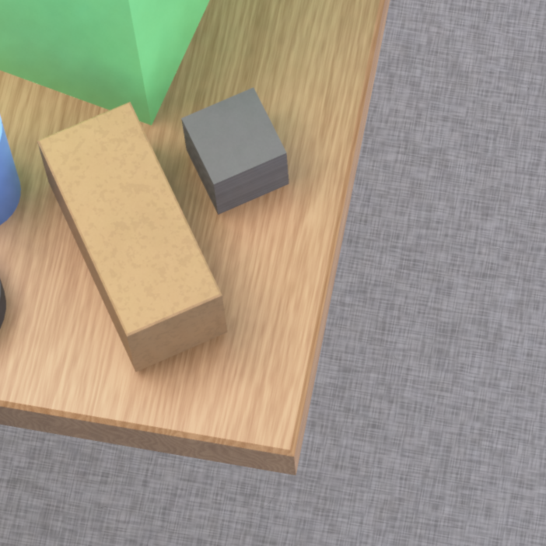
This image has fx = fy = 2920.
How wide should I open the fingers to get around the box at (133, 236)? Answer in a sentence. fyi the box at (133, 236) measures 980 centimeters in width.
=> 980 centimeters can't be right. It looks like about 4.5 centimeters.
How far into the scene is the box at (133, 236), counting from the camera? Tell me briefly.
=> Maybe 118.9 centimeters.
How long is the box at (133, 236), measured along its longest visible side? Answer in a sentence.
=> I'd put the box at (133, 236) at 10.3 centimeters.
